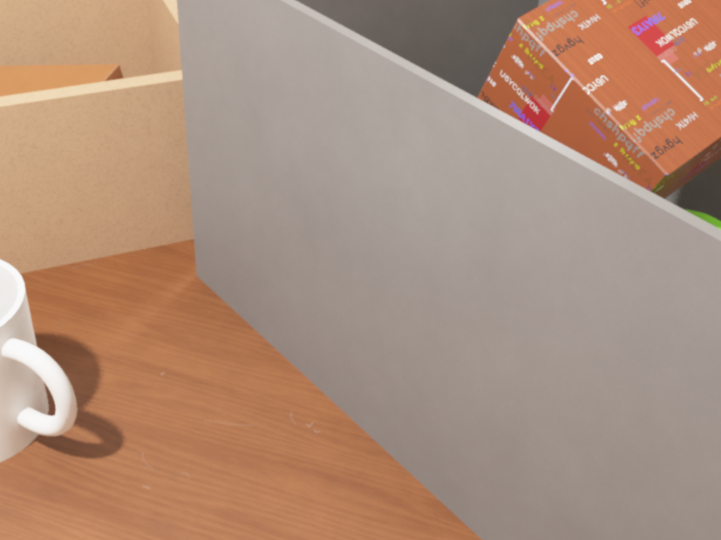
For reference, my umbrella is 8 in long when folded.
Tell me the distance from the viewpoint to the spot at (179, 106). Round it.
24 in.
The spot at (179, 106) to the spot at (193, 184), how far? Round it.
2 in.
